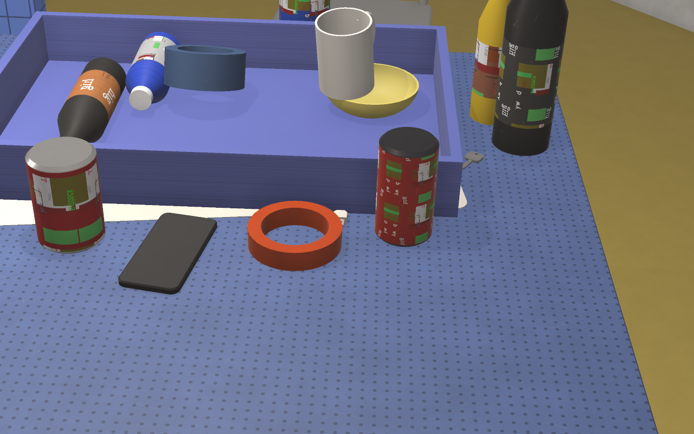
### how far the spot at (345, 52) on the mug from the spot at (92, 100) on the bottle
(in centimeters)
32.9cm.

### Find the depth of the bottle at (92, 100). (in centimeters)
133.6cm.

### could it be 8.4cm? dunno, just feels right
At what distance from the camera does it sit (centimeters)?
133.6cm.

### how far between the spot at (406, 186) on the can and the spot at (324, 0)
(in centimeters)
50.2cm.

